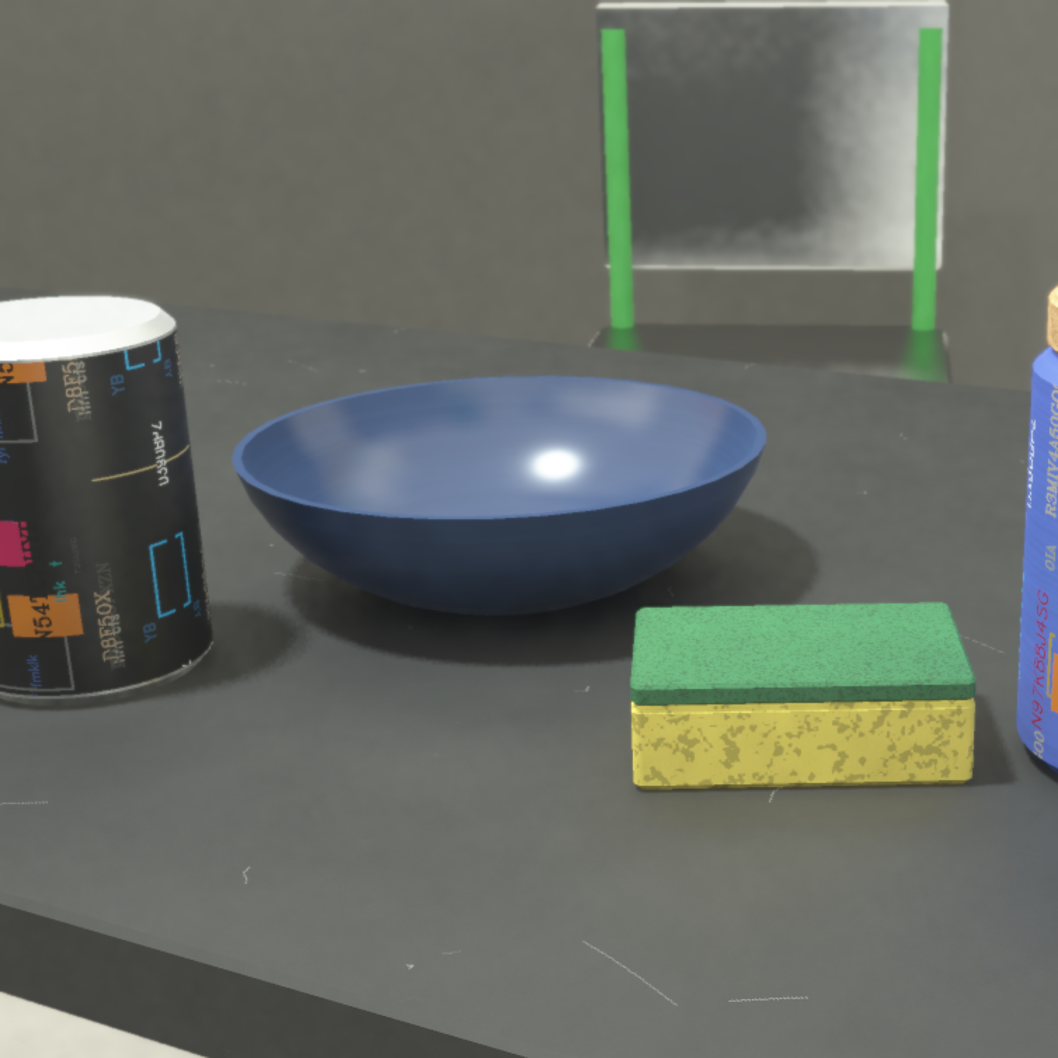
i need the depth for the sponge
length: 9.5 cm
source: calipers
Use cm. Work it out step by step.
Real size = 9.5 cm, as given
Endpoints: (632, 698), (974, 692)
Size in pixels = sqrt((974 - 632)^2 + (698 - 692)^2) = 342 px
Focal length: about 1840 px
Distance = focal length * real size / size in pixels = 1840 * 9.5 / 342 = 51.1 cm
